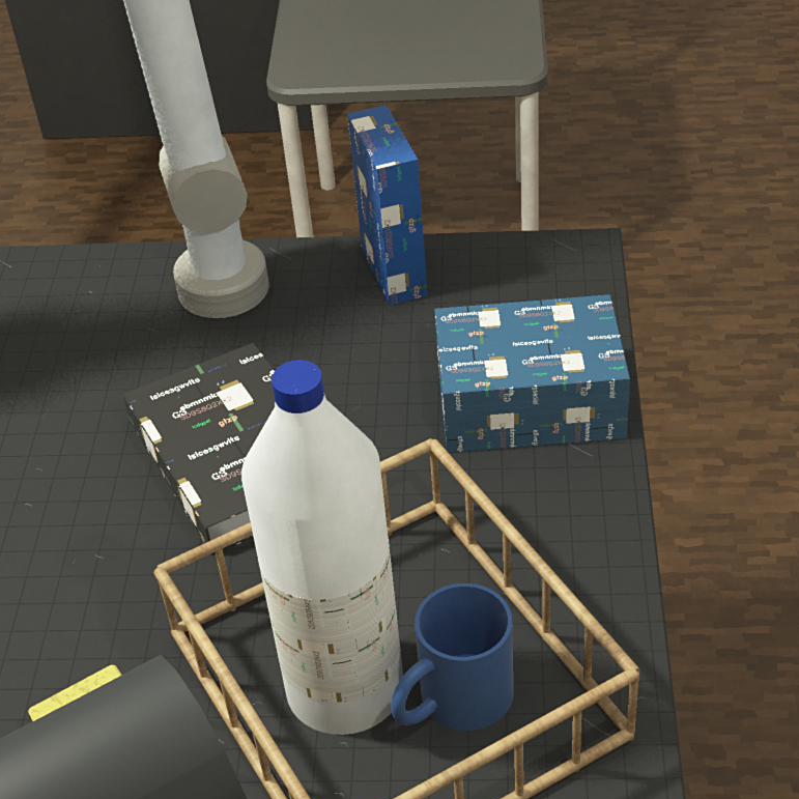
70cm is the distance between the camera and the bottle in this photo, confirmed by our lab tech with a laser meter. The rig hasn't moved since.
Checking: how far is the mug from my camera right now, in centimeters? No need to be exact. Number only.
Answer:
77
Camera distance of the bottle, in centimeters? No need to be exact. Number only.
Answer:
70
